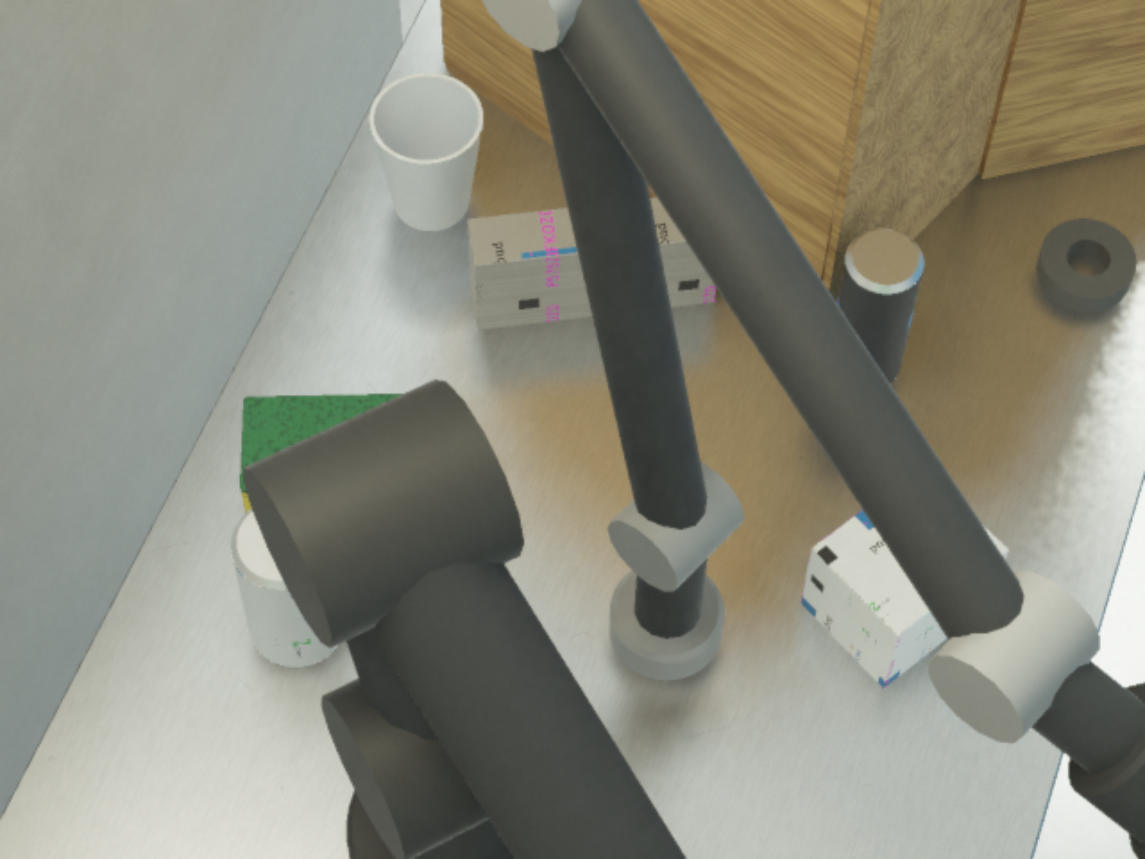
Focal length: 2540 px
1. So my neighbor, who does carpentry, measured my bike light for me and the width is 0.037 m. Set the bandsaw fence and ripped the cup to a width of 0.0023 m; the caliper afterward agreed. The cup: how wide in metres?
Roughly 0.07 m. The 0.0023 m figure must have the wrong number or unit.
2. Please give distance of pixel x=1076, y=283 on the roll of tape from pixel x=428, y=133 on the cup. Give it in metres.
approx. 0.48 m
